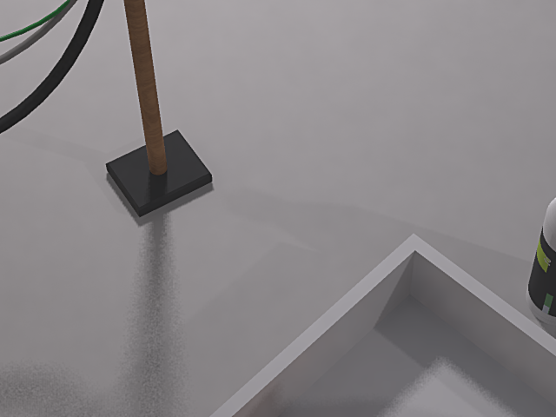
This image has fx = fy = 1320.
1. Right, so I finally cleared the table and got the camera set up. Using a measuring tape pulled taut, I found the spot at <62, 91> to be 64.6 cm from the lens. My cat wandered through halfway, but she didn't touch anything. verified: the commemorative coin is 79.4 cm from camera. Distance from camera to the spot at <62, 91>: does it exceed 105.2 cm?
No.
